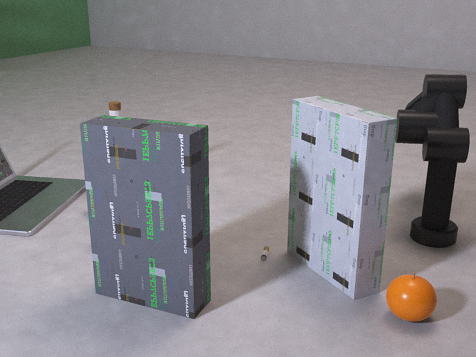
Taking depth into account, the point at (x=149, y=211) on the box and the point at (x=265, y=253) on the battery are 32 cm apart.
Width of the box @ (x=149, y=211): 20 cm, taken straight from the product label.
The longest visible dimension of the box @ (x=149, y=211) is 31 cm.
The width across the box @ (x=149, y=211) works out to 20 cm.
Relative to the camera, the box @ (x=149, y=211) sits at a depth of 89 cm.
